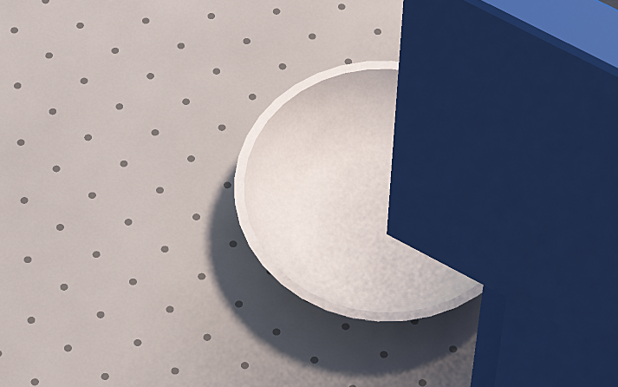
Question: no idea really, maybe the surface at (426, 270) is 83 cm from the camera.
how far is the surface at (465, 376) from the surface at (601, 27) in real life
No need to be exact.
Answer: ~44 cm

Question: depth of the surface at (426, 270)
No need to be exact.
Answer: ~99 cm

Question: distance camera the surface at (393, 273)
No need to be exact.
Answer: ~99 cm

